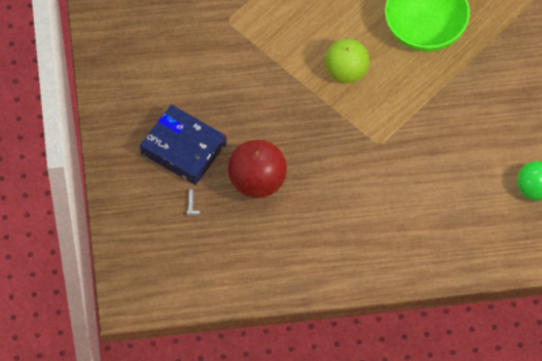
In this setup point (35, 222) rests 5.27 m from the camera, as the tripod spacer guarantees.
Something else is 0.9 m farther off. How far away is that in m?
6.17 m

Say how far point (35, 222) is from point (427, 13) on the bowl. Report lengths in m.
roughly 1.16 m

